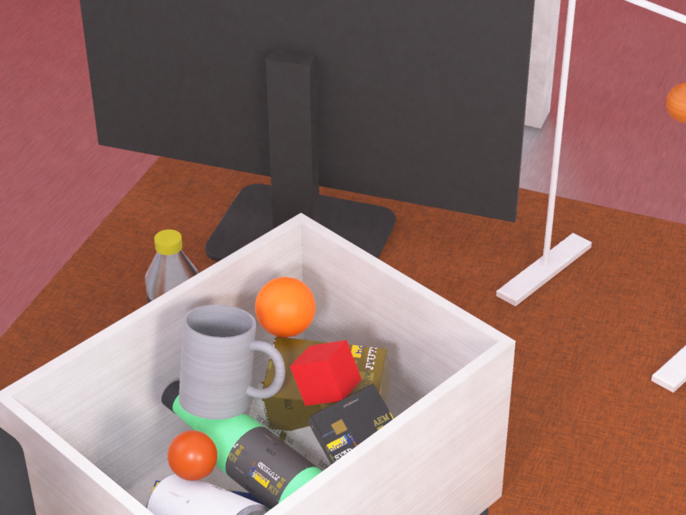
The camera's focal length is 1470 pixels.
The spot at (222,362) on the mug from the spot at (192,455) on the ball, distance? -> Roughly 0.11 meters.
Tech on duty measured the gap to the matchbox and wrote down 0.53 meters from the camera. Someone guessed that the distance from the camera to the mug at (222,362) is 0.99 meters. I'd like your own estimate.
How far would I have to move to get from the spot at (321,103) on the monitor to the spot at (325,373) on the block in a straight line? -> Roughly 0.46 meters.
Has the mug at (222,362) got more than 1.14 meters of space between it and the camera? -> Yep.
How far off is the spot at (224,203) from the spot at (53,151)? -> Roughly 1.43 meters.
